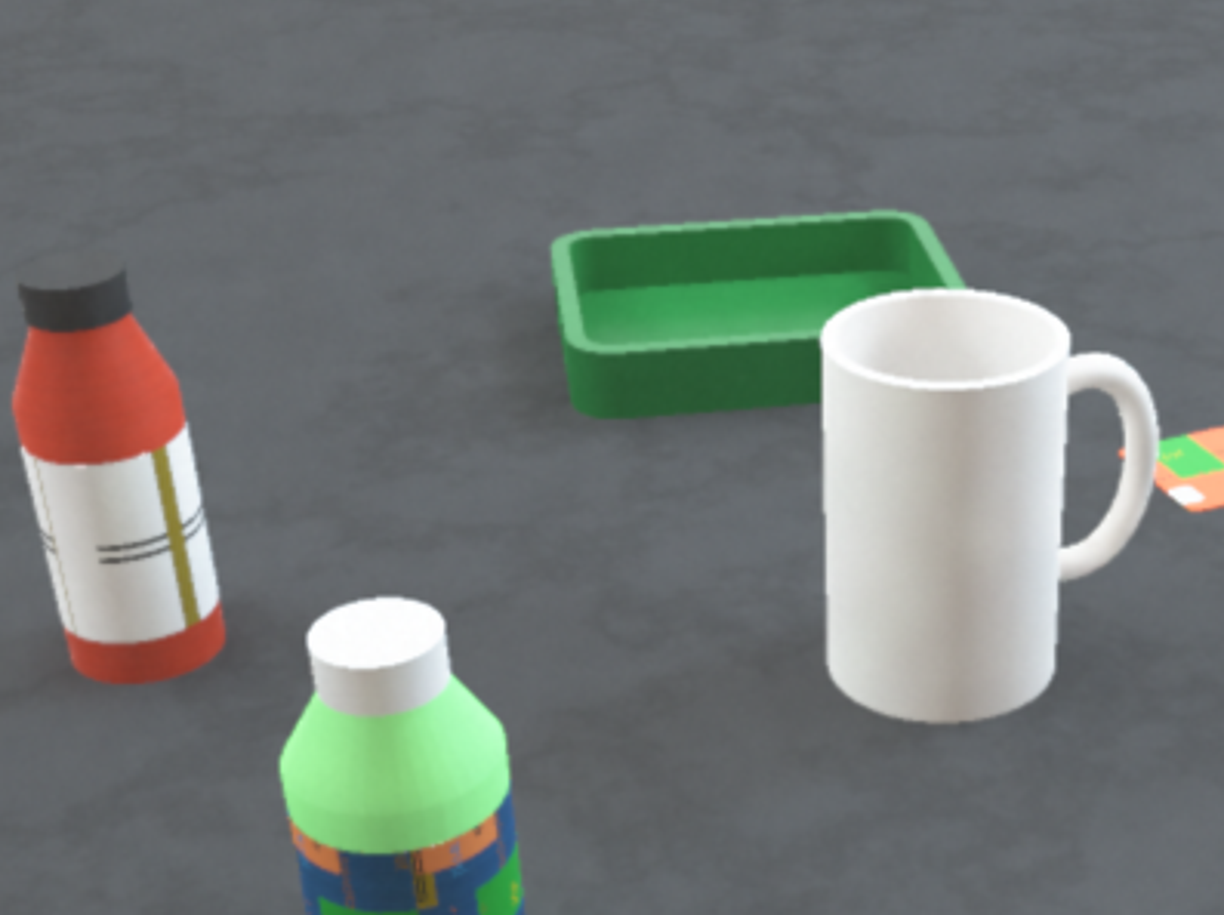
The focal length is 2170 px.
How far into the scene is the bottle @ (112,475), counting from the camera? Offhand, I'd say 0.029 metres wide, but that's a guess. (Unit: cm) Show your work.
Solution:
Actual size ≈ 4.5 cm
Endpoints: (31, 482), (188, 451)
Apparent size = √((188 - 31)² + (482 - 451)²) = 160 px
Distance = focal length × actual size / apparent size = 2170 × 4.5 / 160 = 61.0 cm
